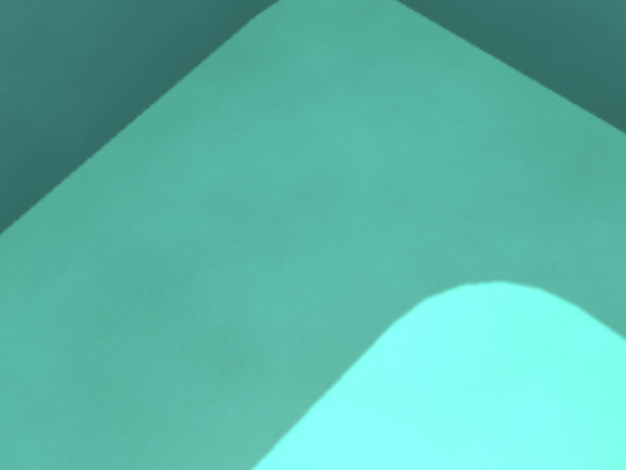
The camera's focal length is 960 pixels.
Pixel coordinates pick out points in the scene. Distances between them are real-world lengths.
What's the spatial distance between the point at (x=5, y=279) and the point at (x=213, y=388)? 6.2 centimetres.
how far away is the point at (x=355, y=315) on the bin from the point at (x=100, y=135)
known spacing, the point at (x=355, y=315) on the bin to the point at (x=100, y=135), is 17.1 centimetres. 17.1 centimetres.
